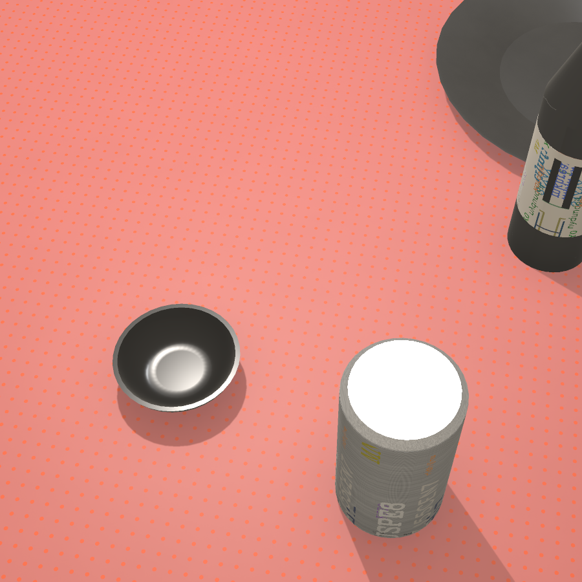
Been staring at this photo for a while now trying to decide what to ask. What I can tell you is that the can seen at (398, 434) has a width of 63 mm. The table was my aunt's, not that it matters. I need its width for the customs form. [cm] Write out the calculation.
True size = 6.3 cm (from the question)
So the width is 6.3 cm.
